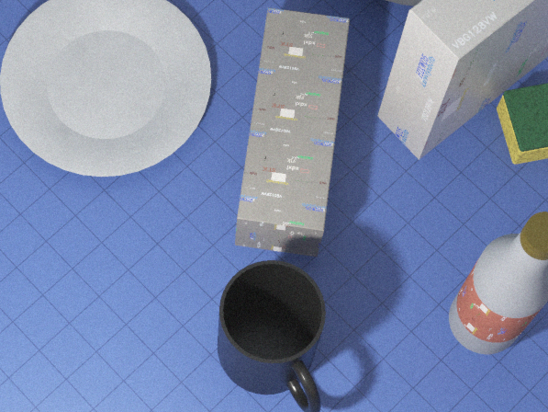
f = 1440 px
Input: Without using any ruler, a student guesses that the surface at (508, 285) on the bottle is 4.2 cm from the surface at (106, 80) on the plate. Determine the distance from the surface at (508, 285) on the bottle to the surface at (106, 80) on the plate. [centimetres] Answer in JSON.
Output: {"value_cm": 42}
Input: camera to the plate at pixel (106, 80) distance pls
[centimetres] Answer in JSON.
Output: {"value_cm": 128.1}
